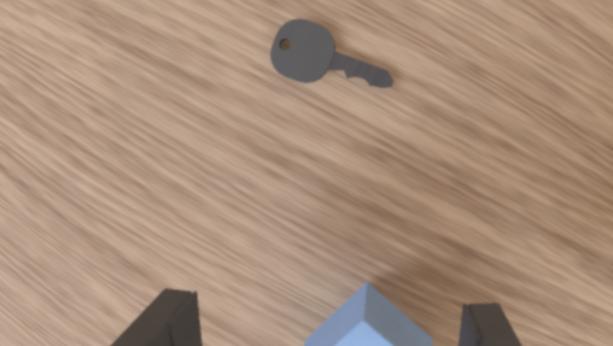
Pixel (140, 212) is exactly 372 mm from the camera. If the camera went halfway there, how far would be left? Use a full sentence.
It works out to 186 mm.

